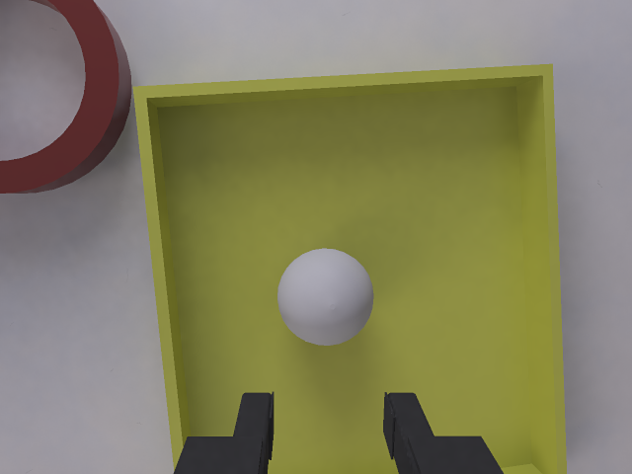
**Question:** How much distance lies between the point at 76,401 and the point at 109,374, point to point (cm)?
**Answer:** Roughly 2.1 cm.

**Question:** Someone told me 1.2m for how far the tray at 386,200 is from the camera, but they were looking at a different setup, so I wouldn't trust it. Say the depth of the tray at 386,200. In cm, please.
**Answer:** Roughly 26.7 cm.

